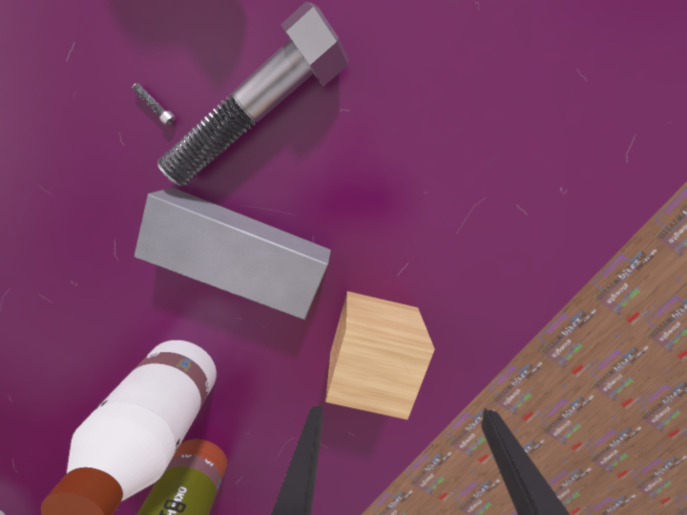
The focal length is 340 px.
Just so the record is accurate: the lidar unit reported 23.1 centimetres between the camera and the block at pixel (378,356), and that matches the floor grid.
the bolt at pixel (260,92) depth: 21 centimetres.
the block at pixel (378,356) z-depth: 23.1 centimetres.
